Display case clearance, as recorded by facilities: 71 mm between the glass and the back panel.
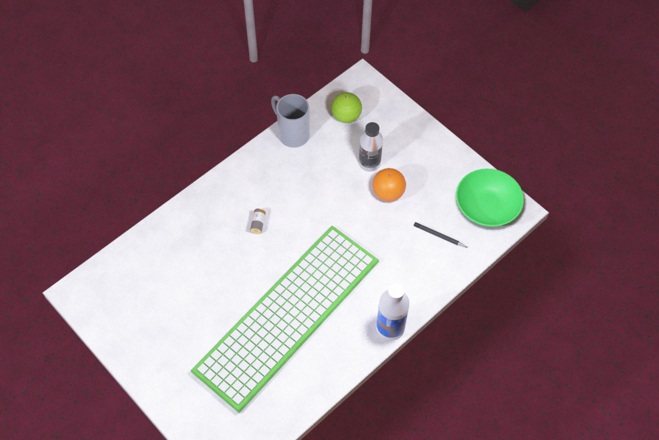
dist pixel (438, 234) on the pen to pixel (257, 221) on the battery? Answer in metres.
About 0.39 meters
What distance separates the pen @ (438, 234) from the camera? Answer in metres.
About 2 meters
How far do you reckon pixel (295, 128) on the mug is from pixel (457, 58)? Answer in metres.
About 1.26 meters
